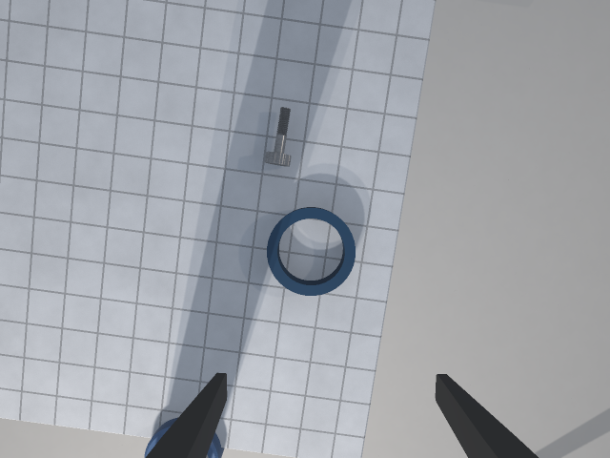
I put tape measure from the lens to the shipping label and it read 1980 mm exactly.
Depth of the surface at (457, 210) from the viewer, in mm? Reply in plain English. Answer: It's roughly 1325 mm from the lens.
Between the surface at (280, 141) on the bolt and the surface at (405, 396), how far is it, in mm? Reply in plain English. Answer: It comes to 1274 mm.
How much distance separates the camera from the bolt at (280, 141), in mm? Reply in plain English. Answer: 414 mm from the camera.
